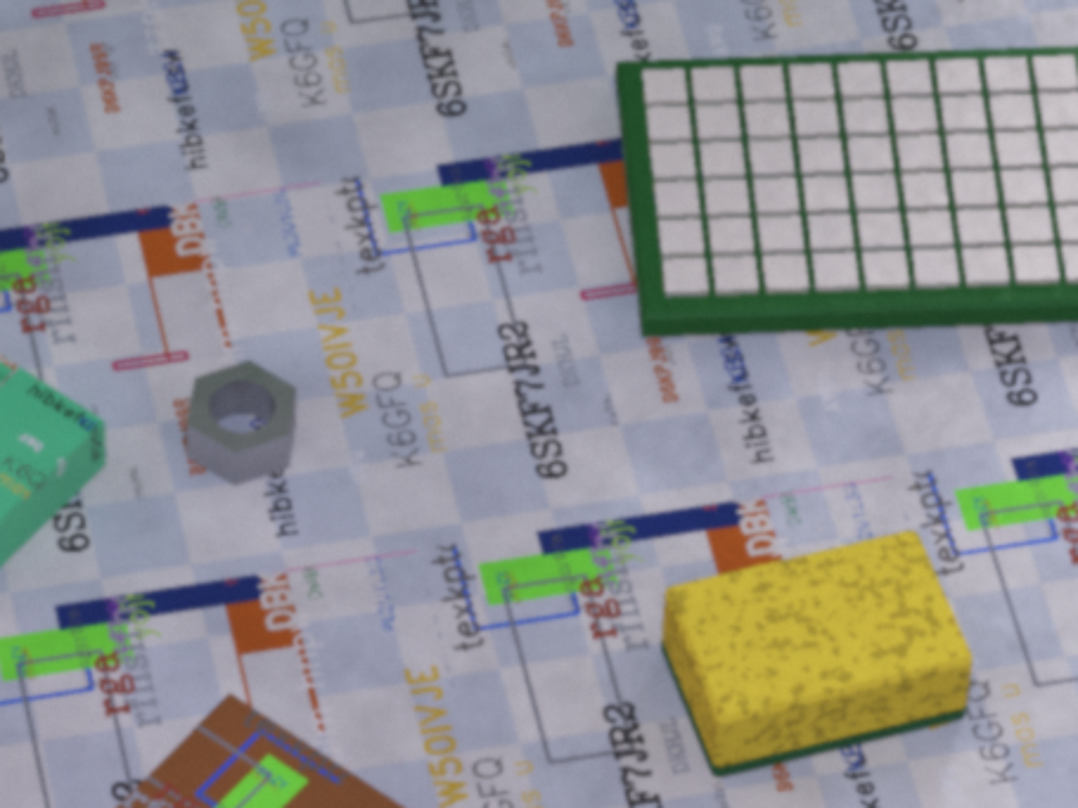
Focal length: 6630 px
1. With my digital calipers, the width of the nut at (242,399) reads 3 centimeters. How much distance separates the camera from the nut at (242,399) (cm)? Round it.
188 centimeters
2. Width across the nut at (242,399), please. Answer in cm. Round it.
3 centimeters
